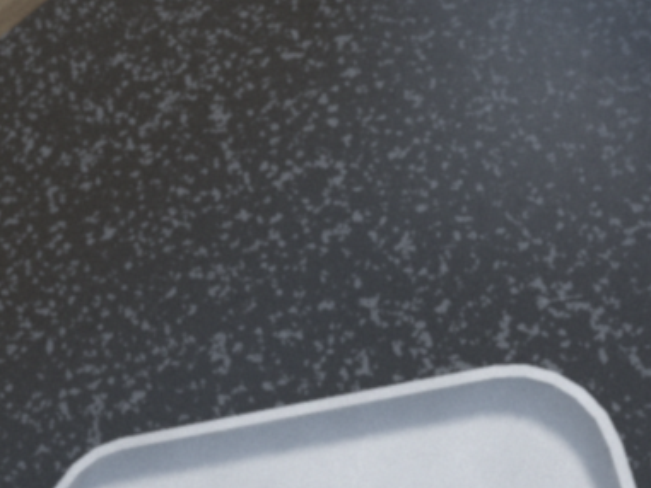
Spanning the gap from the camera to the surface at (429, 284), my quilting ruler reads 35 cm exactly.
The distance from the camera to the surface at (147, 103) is 44.6 cm.
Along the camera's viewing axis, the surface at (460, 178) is 37.3 cm out.
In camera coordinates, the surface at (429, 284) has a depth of 35 cm.
